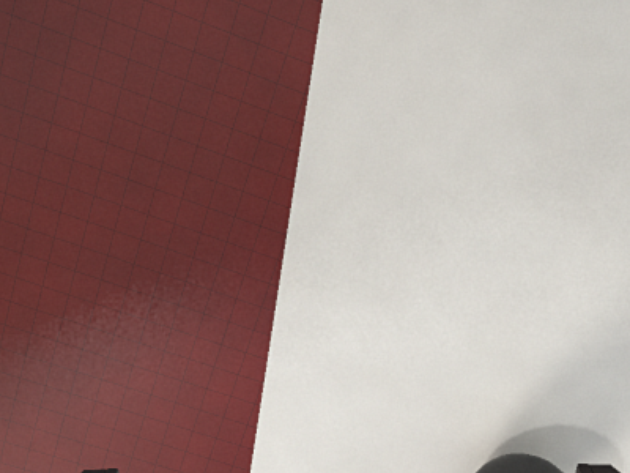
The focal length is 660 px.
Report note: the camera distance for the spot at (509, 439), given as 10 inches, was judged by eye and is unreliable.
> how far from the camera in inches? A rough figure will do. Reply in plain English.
Approximately 13 inches.
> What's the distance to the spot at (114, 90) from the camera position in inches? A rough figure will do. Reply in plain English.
The camera is 12 inches from the spot at (114, 90).
